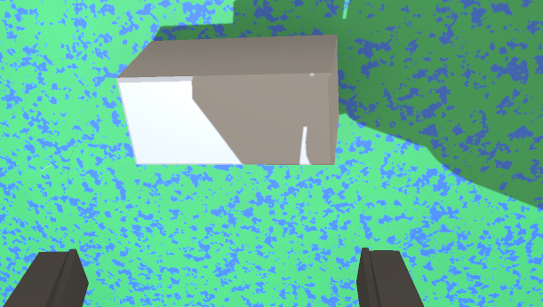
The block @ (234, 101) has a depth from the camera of 201 mm.
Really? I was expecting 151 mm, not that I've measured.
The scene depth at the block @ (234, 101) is 201 mm.
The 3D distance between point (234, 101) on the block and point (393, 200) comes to 101 mm.
